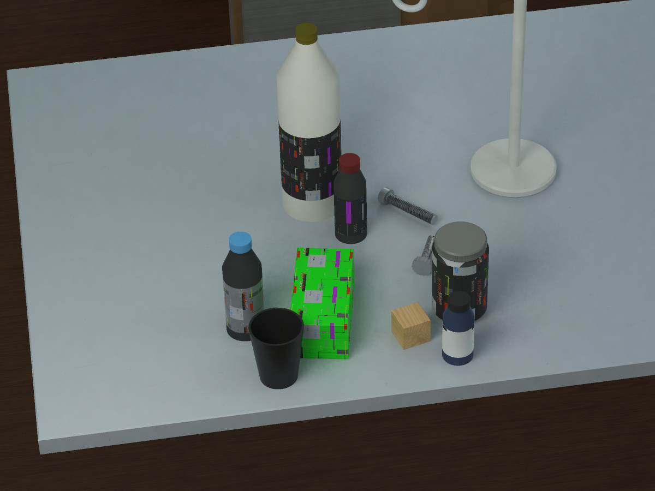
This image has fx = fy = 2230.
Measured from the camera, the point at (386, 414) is 4.19 m away.
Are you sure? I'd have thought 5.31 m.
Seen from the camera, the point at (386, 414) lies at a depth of 4.19 m.
